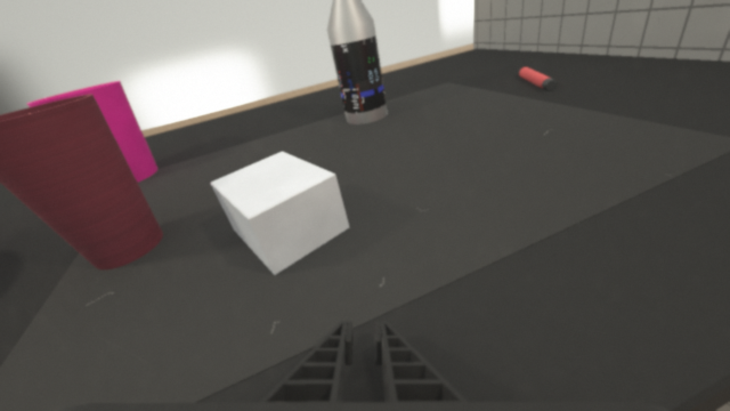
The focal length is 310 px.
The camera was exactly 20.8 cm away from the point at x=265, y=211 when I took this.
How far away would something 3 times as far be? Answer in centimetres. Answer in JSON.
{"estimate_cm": 62.4}

